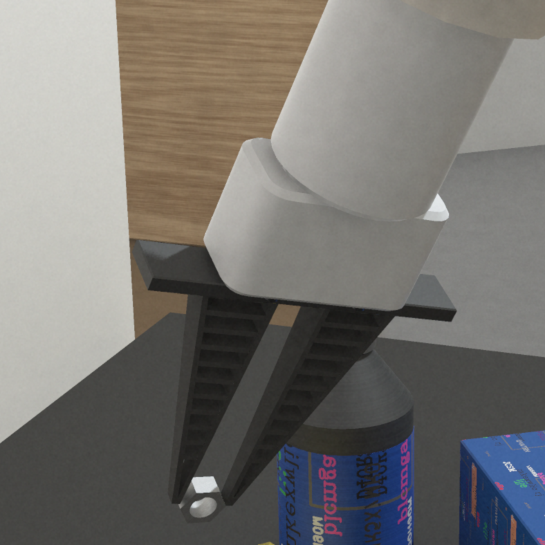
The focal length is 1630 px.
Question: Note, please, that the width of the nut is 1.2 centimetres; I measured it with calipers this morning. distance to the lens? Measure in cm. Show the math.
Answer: Real size ≈ 1.2 cm (as stated)
Edge pixels: (180, 508), (219, 491)
Apparent size = sqrt((219 - 180)^2 + (508 - 491)^2) = 43 px
Distance from the camera = focal length * real size / apparent size = 1630 * 1.2 / 43 = 45.5 cm
